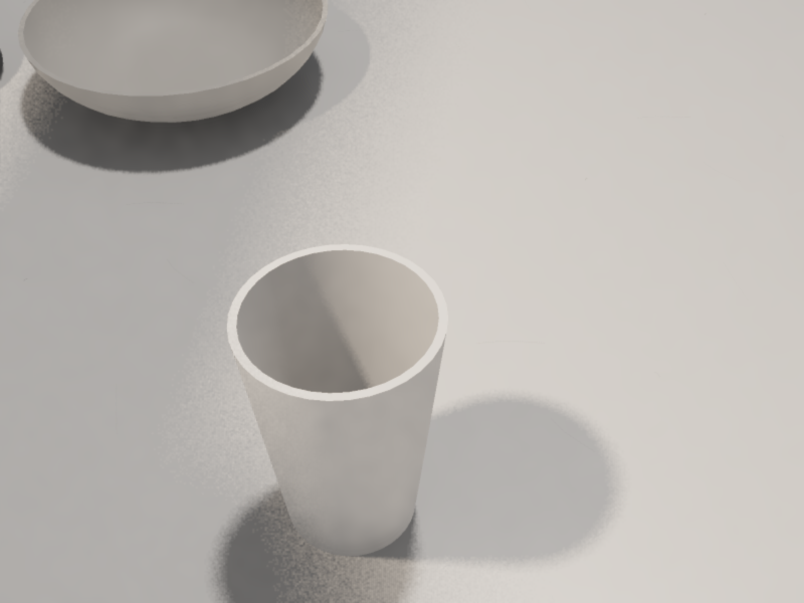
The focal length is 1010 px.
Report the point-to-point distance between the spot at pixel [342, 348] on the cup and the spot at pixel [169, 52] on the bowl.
33.9 centimetres
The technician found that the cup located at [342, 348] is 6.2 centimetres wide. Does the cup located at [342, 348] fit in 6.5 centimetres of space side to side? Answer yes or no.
Yes
